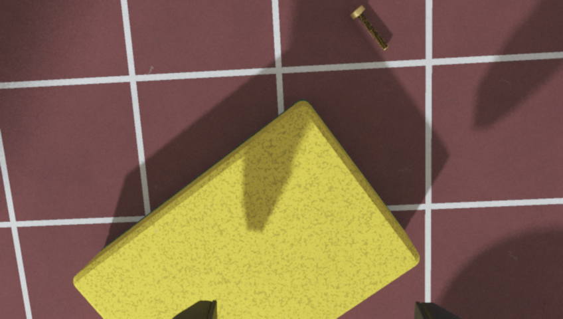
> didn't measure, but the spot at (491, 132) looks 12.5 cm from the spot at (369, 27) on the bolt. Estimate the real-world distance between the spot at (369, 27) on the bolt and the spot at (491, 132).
Approx. 6.5 cm
